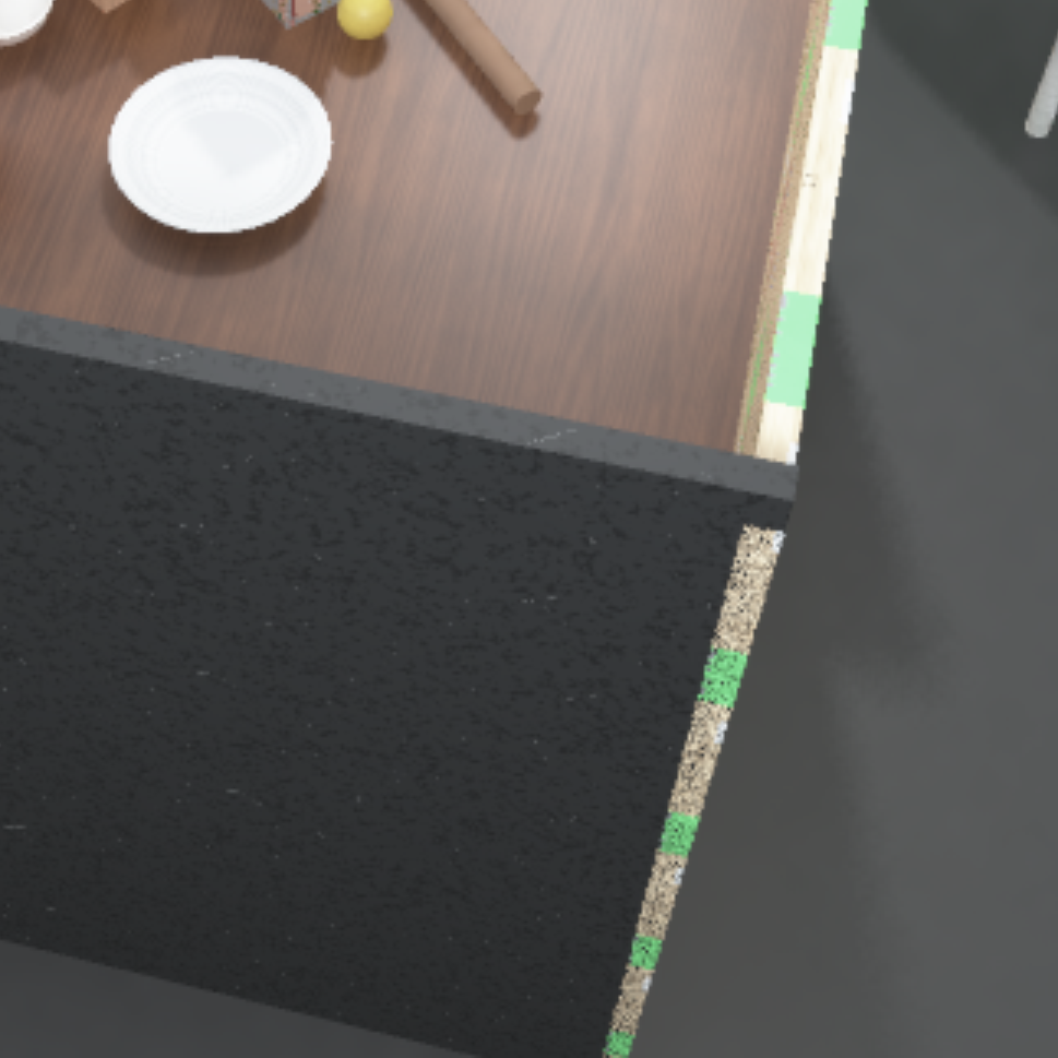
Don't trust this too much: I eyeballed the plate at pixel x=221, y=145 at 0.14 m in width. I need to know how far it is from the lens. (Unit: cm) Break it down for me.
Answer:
True size ≈ 16.3 cm
Opposite edges: (109, 144), (329, 144)
Size in the image = 329 − 109 = 220 px
Focal length ≈ 2190 px
Distance from the camera = focal length × true size / size in the image = 2190 × 16.3 / 220 = 162.3 cm
